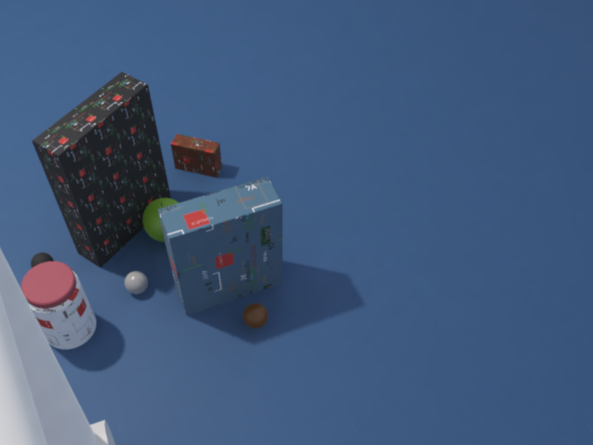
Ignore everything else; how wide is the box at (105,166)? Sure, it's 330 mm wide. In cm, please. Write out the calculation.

True span = 33.0 cm, as given
So the width is 33.0 cm.
